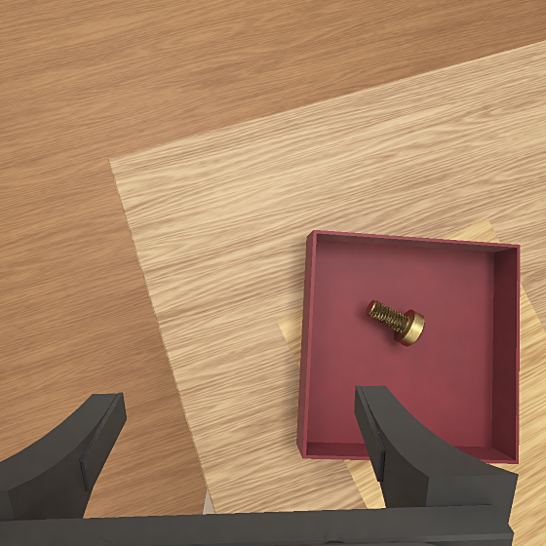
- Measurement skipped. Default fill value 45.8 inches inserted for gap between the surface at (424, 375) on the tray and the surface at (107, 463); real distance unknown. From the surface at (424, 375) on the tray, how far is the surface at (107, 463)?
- 43.6 inches
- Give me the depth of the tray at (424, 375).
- 17.6 inches
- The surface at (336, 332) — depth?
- 17.4 inches
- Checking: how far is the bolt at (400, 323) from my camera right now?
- 16.5 inches
